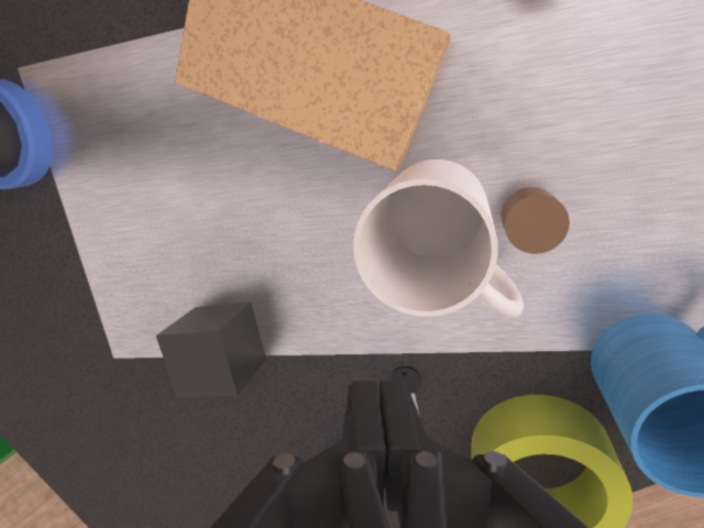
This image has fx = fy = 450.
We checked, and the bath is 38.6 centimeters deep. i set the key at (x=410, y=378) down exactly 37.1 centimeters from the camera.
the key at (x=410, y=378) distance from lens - 37.1 centimeters
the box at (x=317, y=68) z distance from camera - 28.8 centimeters
